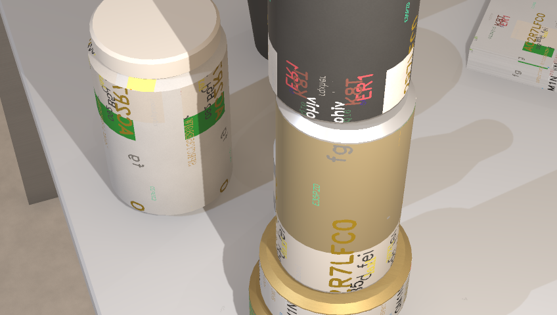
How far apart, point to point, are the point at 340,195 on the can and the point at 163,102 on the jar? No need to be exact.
approx. 15 cm
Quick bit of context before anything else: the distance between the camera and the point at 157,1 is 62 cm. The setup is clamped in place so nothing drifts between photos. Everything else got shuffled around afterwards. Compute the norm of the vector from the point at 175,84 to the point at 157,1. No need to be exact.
approx. 6 cm
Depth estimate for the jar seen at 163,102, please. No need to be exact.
approx. 60 cm
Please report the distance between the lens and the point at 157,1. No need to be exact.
62 cm
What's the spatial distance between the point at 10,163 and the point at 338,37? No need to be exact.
approx. 159 cm
